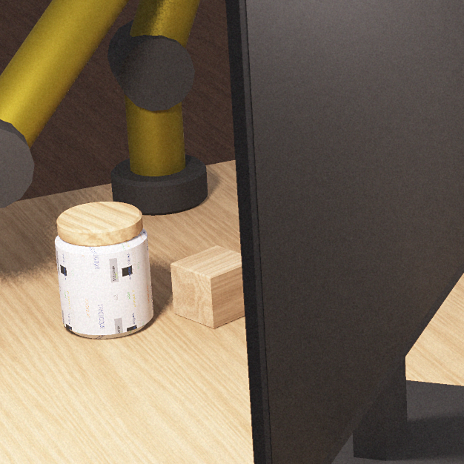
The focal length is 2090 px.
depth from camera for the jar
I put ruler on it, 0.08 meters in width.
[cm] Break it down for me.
Physical span = 8.0 cm (as stated)
Edges: (57, 274), (149, 265)
Span in pixels = sqrt((149 - 57)^2 + (274 - 265)^2) = 92 px
Depth = focal length * physical span / span in pixels = 2090 * 8.0 / 92 = 181.7 cm
